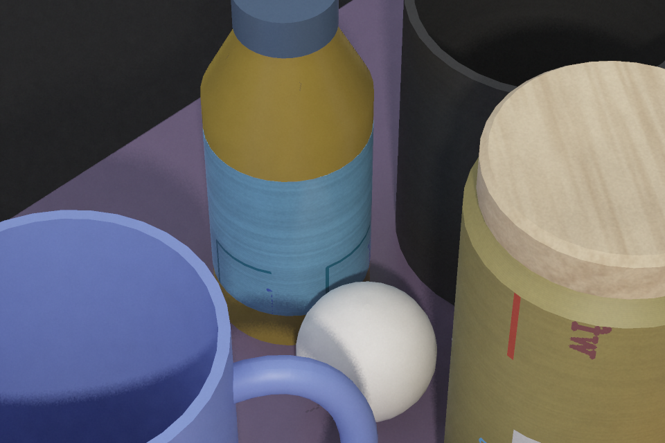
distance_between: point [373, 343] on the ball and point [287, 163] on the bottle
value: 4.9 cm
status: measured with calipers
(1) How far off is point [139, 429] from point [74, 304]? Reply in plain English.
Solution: I get 4.8 cm.
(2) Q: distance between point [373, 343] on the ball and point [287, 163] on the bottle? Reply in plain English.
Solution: It comes to 4.9 cm.
